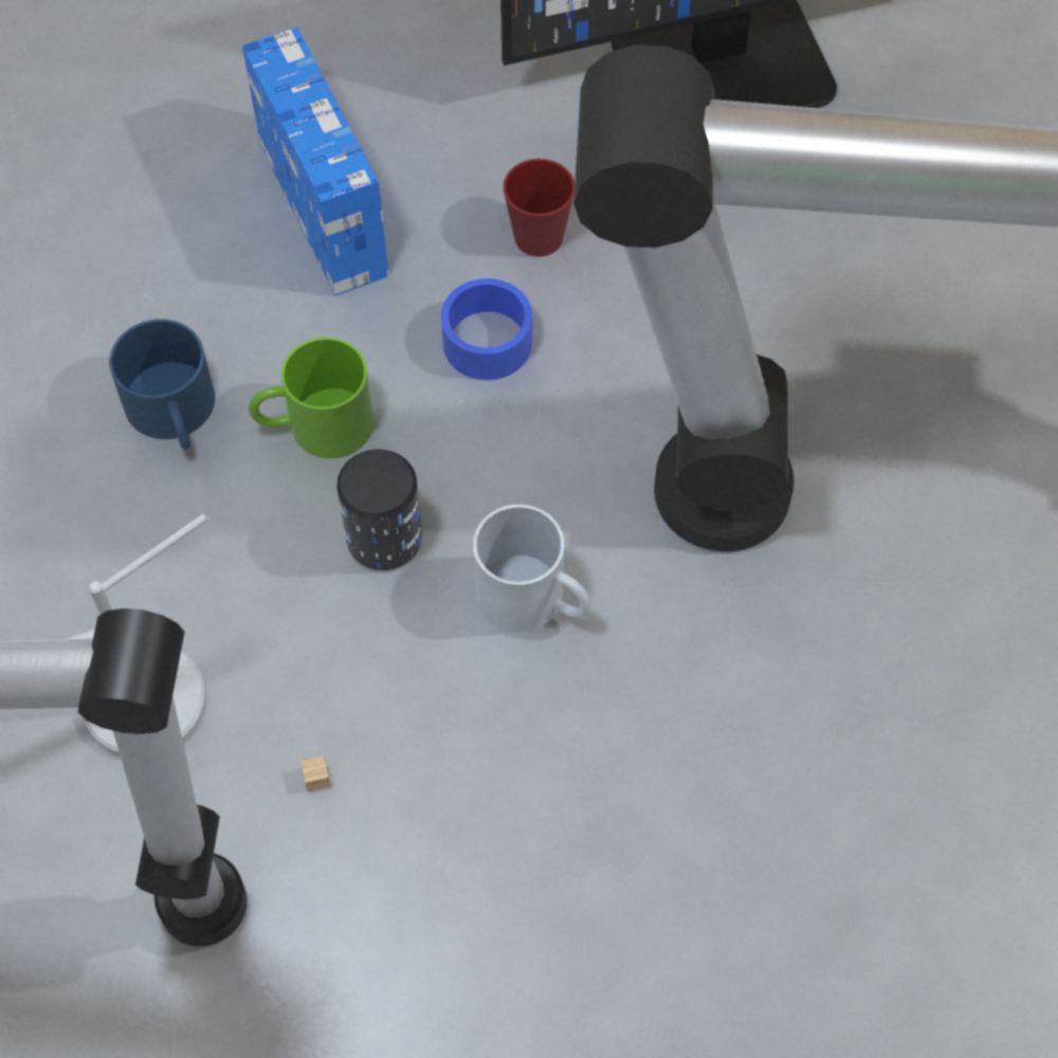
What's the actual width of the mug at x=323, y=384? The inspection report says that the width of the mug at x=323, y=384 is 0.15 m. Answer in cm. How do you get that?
Real size ≈ 15.0 cm (given)
There's nothing to calculate: the width is 15.0 cm.
